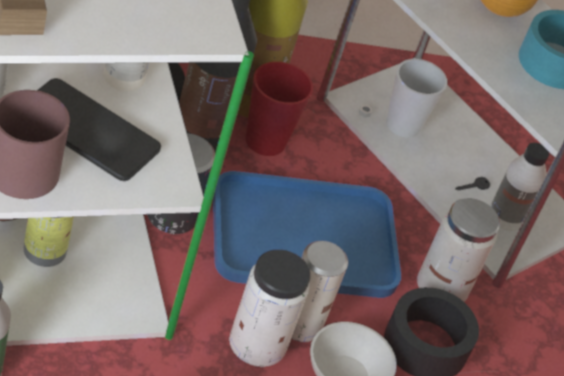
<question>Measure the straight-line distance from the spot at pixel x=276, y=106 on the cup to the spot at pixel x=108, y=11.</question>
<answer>~1.7 feet</answer>
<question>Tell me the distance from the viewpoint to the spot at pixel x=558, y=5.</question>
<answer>~12.2 feet</answer>
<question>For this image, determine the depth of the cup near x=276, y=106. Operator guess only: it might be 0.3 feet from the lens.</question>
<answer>~6.6 feet</answer>
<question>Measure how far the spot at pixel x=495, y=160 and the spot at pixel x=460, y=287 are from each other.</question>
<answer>~0.9 feet</answer>
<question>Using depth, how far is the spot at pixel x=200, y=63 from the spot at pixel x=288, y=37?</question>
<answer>~0.5 feet</answer>
